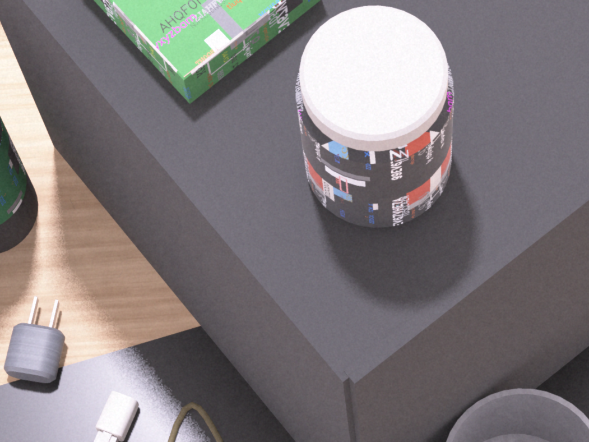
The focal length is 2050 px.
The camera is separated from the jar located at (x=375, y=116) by 84 centimeters.
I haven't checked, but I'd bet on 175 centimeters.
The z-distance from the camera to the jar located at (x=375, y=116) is 84 centimeters.
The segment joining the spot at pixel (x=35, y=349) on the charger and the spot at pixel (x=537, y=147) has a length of 38 centimeters.
